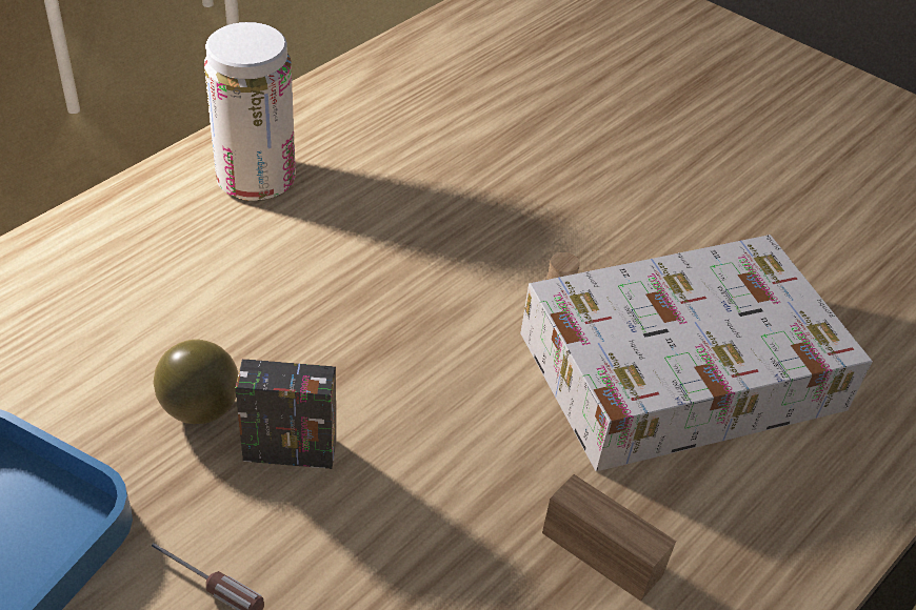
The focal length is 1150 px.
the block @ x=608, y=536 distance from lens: 0.798m
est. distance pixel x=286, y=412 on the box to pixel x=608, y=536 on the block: 0.246m
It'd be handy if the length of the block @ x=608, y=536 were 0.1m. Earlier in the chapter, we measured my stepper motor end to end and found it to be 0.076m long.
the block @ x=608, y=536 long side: 0.094m
